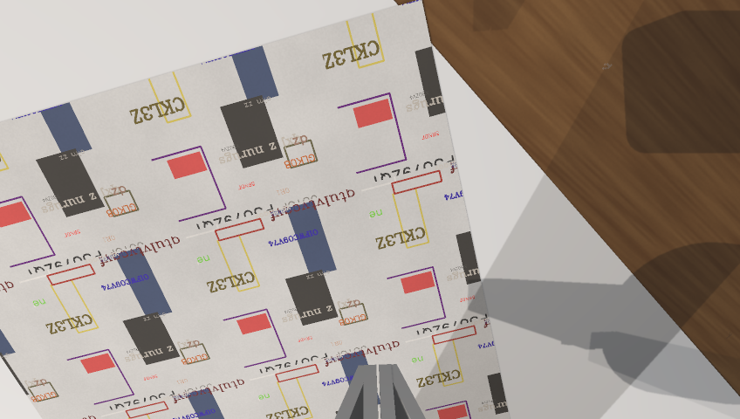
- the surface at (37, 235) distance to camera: 175 mm
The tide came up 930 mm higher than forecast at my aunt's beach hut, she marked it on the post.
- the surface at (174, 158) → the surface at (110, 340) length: 89 mm
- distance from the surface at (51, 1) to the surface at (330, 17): 93 mm
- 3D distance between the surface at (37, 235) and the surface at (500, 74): 189 mm
